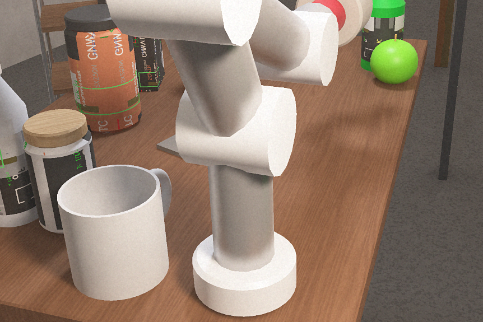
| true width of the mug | 8.5 cm |
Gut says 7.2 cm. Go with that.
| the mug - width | 8.5 cm |
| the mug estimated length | 12.2 cm |
